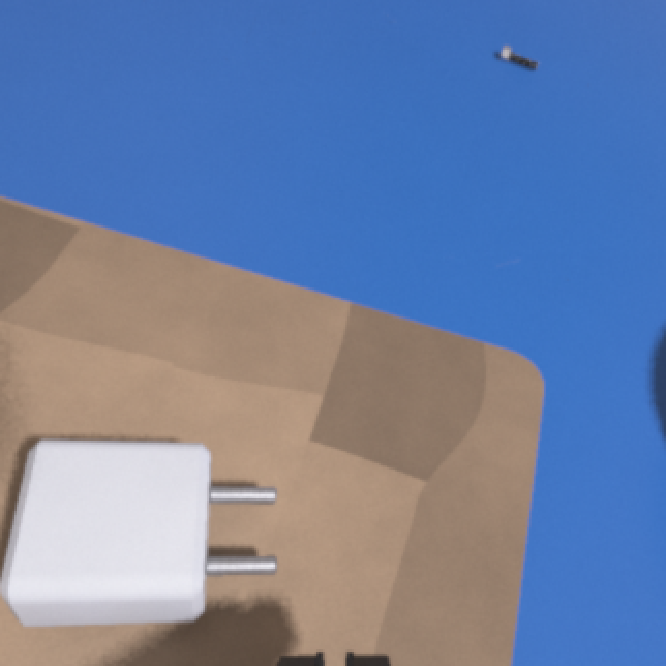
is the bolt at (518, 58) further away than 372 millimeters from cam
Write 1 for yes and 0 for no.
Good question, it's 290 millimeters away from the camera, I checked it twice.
0.
